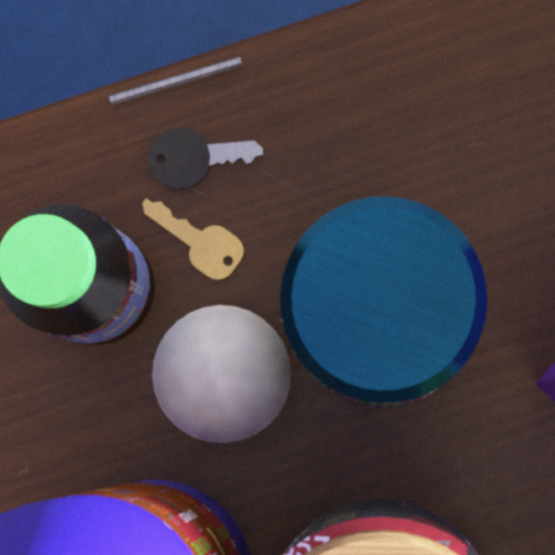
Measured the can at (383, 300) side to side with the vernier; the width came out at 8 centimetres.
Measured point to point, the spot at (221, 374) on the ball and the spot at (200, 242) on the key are 9 centimetres apart.
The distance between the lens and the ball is 71 centimetres.
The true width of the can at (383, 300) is 8 centimetres.
